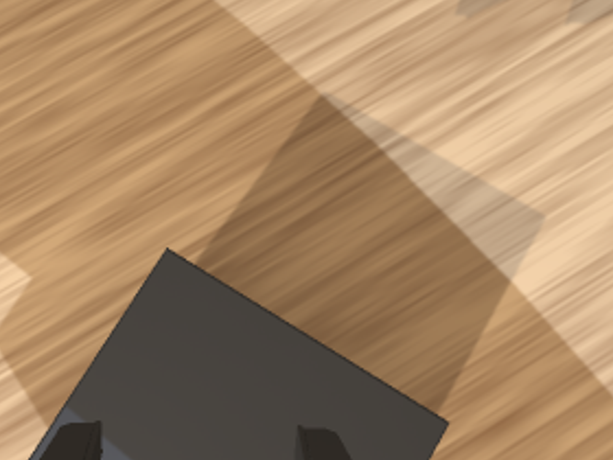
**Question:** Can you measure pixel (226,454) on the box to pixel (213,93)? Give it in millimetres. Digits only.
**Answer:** 124

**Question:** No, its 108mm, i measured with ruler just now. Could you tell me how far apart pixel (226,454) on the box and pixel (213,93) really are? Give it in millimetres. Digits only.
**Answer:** 108

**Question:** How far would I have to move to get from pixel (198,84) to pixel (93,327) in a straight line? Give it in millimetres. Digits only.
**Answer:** 78

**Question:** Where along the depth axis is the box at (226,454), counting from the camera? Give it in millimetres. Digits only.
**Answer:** 125

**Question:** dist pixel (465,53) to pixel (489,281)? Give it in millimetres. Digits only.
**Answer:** 69

